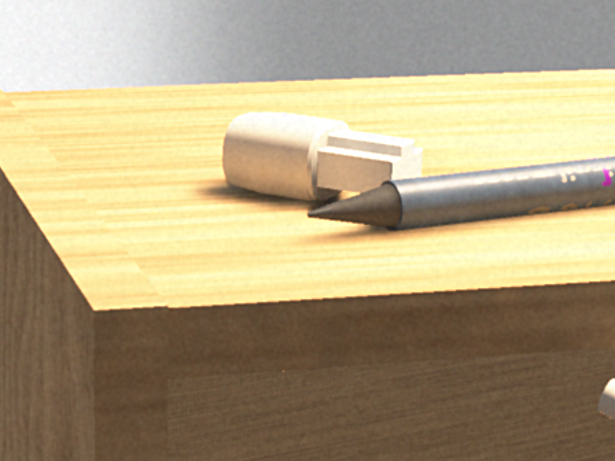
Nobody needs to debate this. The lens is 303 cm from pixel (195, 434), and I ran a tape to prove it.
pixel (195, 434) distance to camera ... 303 cm
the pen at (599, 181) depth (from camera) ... 35 cm
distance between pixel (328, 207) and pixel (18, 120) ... 10 cm
